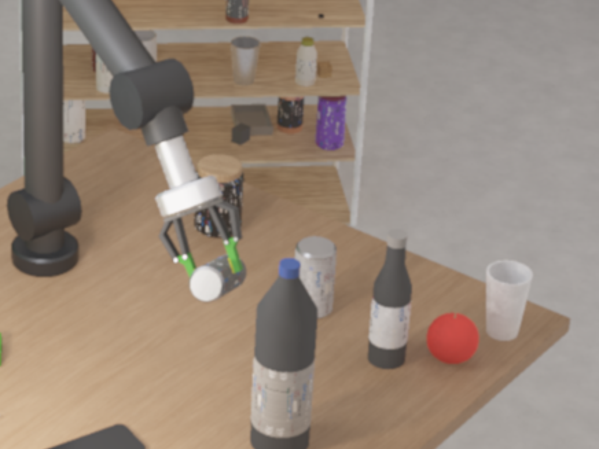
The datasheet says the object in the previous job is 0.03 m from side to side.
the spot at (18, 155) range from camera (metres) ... 5.1
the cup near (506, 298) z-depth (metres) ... 3.1
